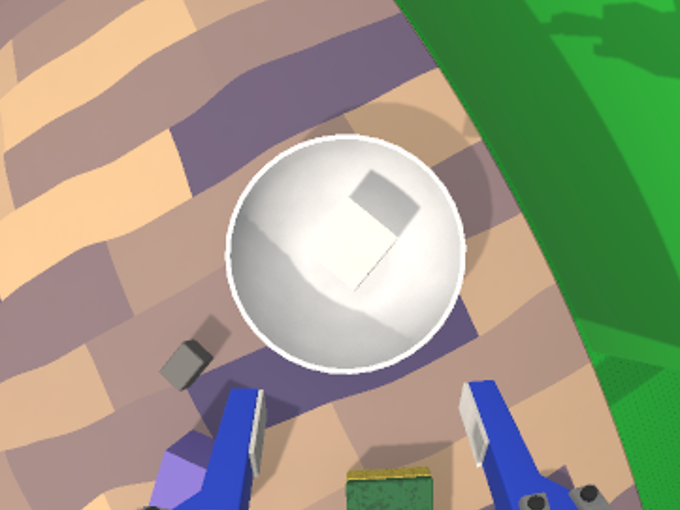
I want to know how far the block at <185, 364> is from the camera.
285 mm
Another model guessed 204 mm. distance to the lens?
285 mm
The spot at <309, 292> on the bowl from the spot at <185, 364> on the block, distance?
93 mm
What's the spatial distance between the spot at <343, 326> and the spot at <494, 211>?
127 mm
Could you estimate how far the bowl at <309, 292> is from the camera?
304 mm
